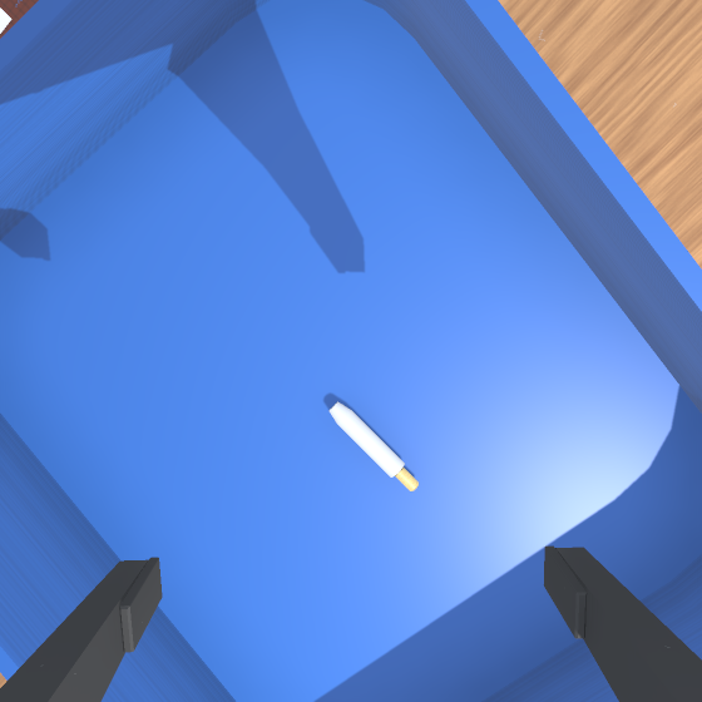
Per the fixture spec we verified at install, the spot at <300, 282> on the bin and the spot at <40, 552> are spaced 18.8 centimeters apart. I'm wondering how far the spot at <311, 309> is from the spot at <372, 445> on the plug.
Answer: Approximately 7.8 centimeters
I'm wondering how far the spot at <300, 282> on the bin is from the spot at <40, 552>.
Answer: 18.8 centimeters
